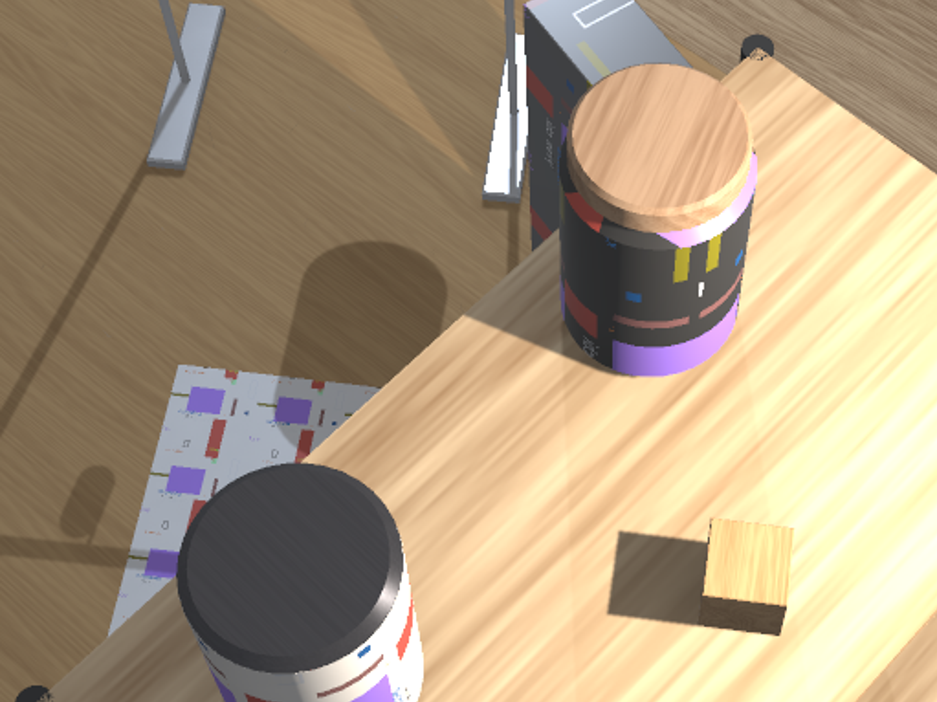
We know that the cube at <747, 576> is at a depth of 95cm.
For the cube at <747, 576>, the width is 4cm.
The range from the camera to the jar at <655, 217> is 91.3cm.
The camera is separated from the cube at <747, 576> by 95cm.
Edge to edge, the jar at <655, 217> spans 9.1cm.
